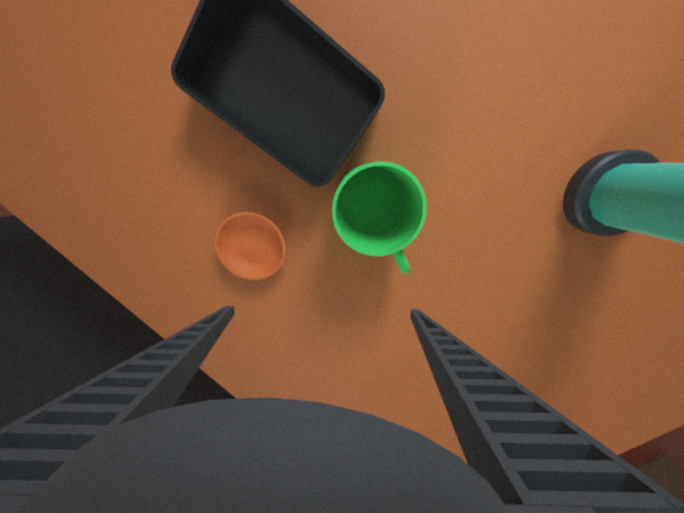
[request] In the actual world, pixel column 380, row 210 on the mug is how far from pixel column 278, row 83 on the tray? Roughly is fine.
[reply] 17cm.
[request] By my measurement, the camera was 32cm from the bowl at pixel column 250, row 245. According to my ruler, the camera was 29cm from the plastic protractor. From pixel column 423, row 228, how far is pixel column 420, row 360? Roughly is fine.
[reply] 19cm.
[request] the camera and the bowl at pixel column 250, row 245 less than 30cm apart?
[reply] No.
